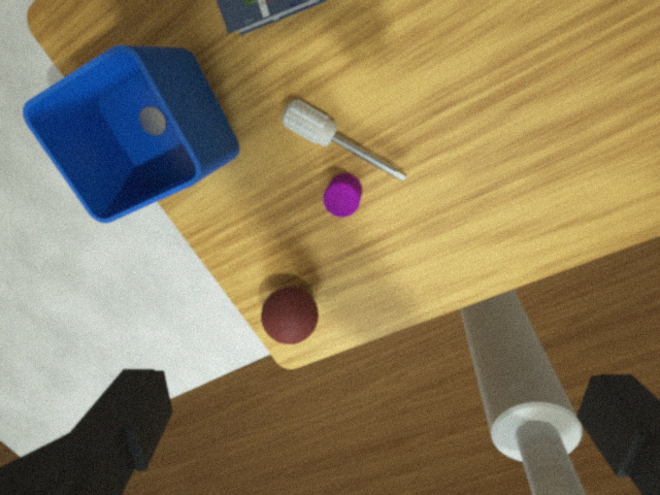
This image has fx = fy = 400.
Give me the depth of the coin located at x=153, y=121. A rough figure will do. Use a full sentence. The distance between the lens and the coin located at x=153, y=121 is 14 inches.
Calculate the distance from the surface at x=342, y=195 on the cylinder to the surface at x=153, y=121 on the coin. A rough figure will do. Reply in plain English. Straight-line distance, the surface at x=342, y=195 on the cylinder to the surface at x=153, y=121 on the coin: 7 inches.
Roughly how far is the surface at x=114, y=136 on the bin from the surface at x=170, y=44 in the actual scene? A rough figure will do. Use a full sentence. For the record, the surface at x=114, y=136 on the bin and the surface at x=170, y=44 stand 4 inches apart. As the crow flies, the surface at x=114, y=136 on the bin to the surface at x=170, y=44 is 4 inches.
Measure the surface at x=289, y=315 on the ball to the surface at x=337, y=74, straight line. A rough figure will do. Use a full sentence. A string stretched from the surface at x=289, y=315 on the ball to the surface at x=337, y=74 would measure 8 inches.
